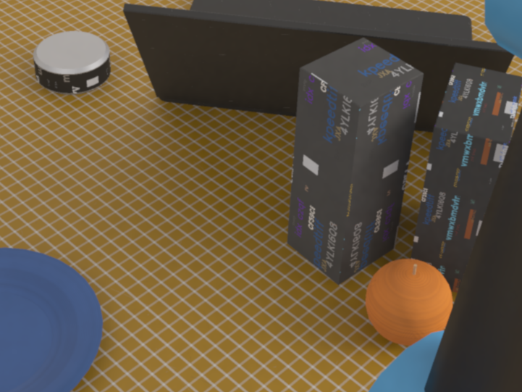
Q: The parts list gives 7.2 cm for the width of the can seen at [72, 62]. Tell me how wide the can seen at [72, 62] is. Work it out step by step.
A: Real size ~ 7.2 cm (from the question)
There's nothing to calculate: the width is 7.2 cm.
